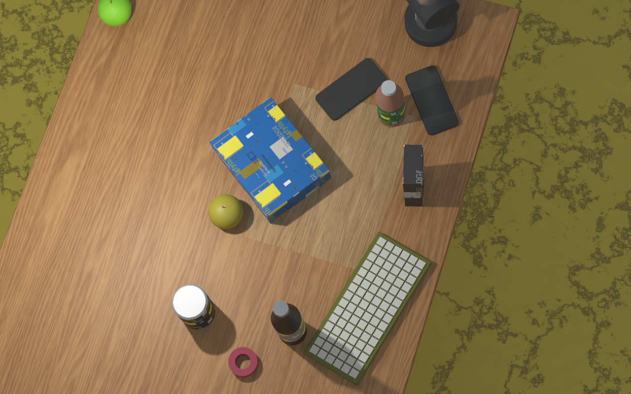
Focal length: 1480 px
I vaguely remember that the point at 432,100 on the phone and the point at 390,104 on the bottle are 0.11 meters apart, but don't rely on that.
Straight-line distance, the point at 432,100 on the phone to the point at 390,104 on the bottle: 0.16 meters.
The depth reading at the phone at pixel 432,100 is 3.18 meters.
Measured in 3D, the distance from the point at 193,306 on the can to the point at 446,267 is 1.03 meters.
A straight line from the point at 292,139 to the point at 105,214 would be 0.44 meters long.
